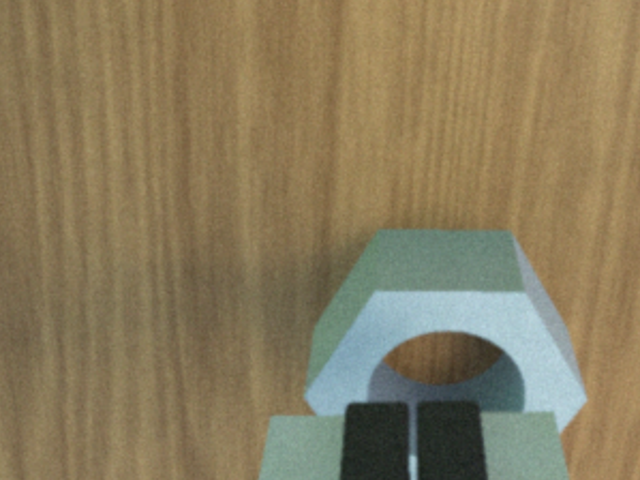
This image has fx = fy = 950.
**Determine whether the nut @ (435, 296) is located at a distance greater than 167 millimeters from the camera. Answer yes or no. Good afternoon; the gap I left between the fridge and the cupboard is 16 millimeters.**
no

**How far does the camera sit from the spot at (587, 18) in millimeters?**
139 millimeters

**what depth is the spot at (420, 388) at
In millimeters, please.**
171 millimeters

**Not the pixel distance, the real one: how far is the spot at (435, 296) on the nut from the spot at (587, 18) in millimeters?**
48 millimeters

